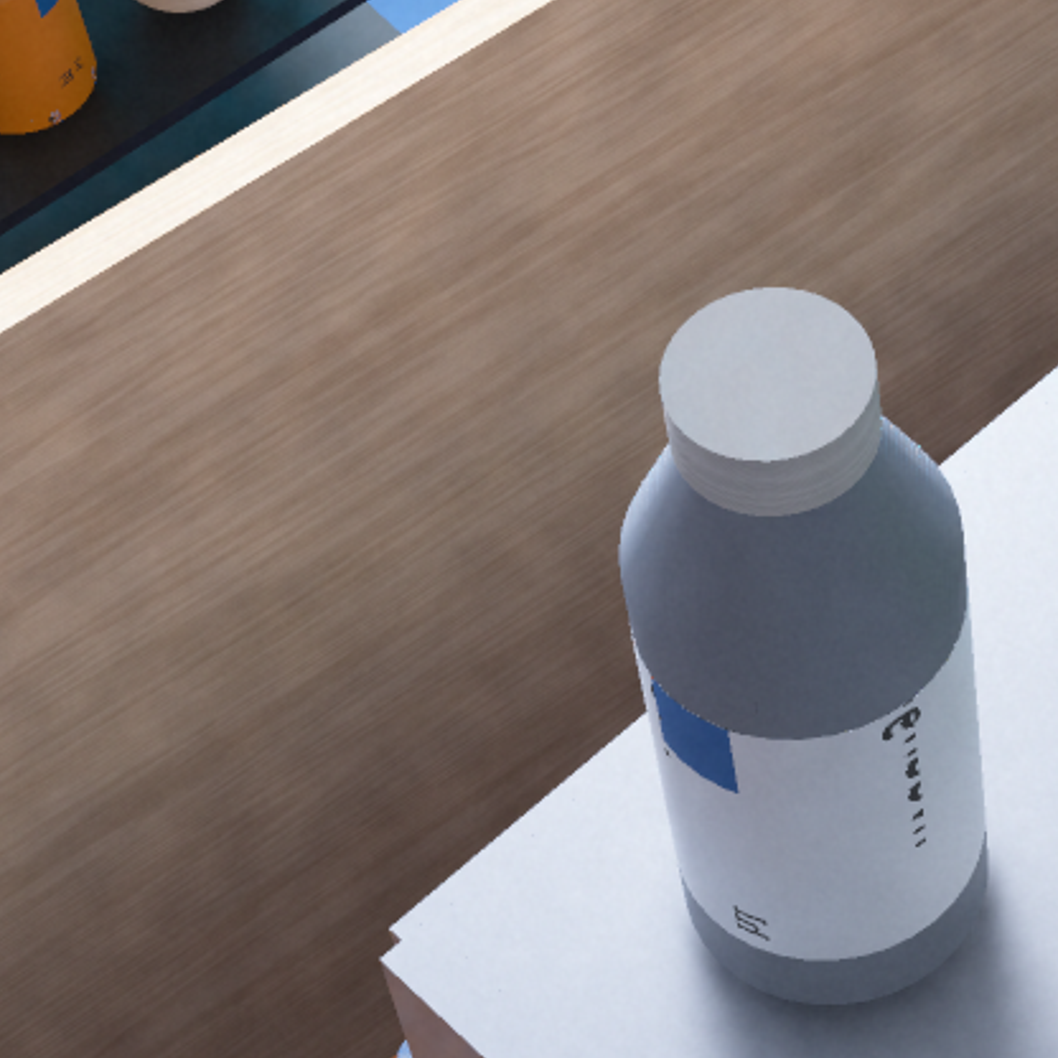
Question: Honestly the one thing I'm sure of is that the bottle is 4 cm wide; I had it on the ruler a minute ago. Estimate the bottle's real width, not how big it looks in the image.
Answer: 4 cm.

